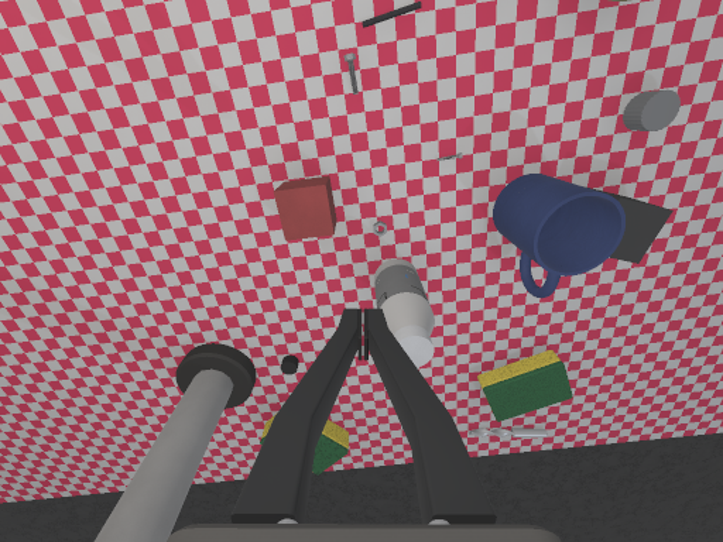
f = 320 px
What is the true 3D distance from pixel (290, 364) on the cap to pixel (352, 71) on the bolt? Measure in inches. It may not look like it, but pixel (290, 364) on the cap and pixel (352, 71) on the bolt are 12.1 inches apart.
12.1 inches

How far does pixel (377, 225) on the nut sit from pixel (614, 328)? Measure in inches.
12.3 inches

